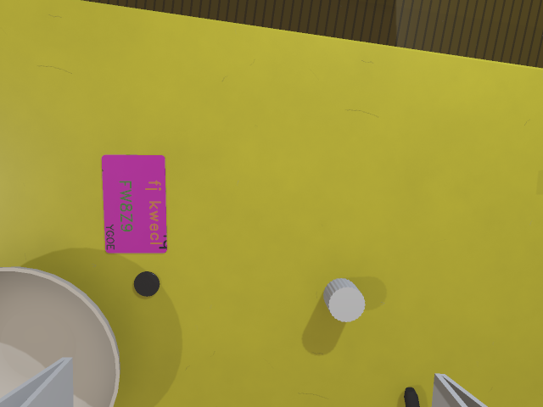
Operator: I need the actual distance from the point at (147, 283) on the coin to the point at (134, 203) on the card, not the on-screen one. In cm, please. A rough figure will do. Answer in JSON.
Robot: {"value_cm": 7}
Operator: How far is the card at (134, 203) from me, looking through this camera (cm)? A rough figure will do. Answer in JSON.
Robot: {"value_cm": 38}
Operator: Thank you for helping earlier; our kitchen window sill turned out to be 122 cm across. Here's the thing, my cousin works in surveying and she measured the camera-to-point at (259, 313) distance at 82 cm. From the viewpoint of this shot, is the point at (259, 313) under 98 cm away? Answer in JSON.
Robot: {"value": true}
